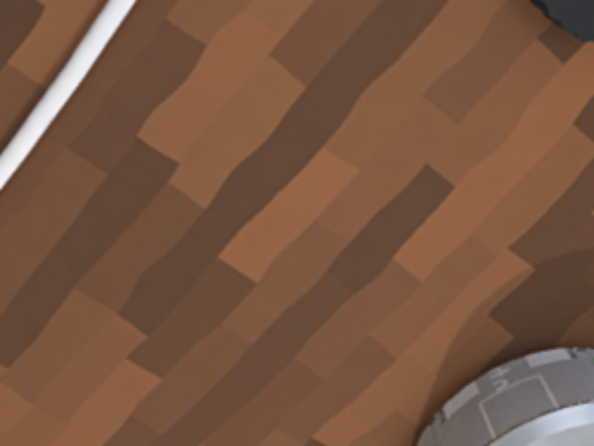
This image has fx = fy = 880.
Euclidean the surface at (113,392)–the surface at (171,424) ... 0.021 m
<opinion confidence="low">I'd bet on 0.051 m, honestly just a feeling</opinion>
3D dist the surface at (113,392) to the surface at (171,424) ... 0.021 m
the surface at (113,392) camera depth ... 0.251 m
